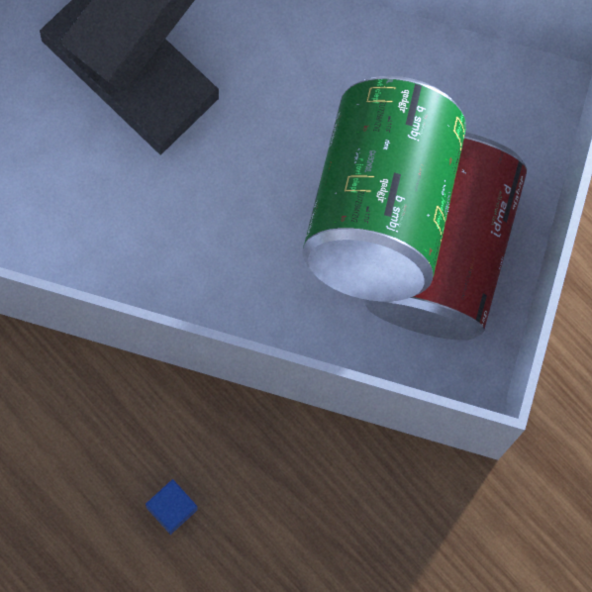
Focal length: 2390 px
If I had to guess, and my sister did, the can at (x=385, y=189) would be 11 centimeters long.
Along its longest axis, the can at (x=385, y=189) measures 13 centimeters.
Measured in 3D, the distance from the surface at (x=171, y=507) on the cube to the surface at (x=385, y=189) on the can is 24 centimeters.
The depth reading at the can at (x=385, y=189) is 132 centimeters.
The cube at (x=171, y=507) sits 140 centimeters from the camera.
